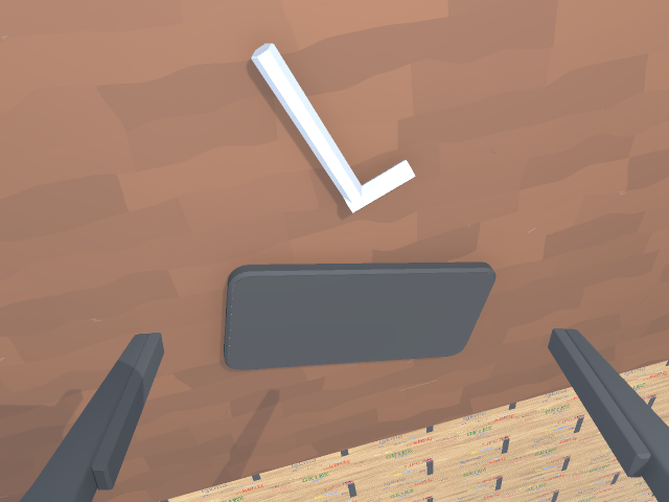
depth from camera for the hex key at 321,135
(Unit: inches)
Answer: 8.1 inches
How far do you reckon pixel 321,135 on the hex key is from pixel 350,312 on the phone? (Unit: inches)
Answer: 4 inches
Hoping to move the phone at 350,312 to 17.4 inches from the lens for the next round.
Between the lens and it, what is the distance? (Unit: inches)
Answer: 10.7 inches
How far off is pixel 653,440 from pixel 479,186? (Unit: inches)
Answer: 7 inches
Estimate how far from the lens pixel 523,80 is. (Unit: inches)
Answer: 8.6 inches
